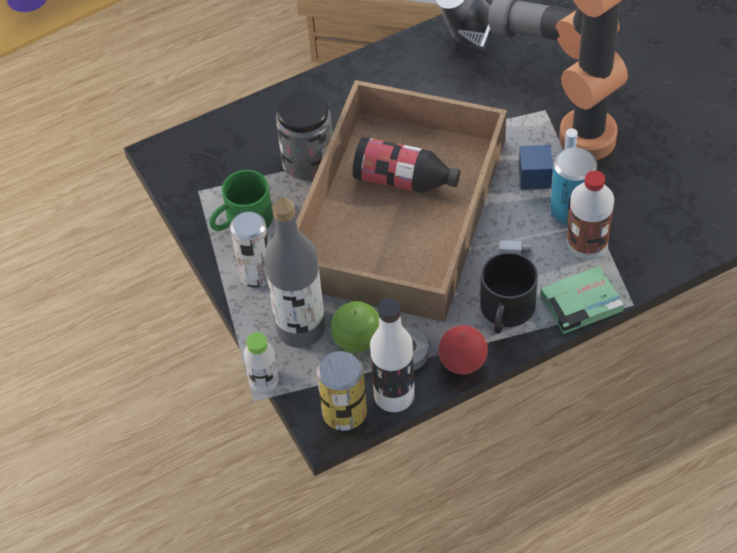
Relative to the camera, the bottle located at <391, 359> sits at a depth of 7.1 feet.
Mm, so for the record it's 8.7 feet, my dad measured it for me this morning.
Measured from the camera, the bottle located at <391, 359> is 8.7 feet away.
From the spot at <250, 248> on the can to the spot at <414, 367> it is 1.2 feet.
